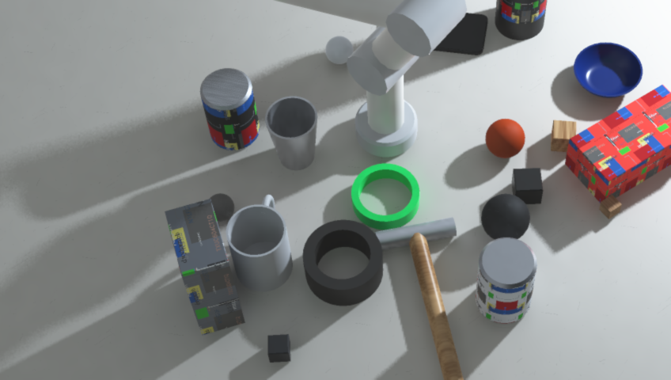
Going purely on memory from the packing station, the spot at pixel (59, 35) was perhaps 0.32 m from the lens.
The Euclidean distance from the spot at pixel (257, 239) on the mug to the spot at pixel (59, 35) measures 0.51 m.
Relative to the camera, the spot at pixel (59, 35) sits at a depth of 1.95 m.
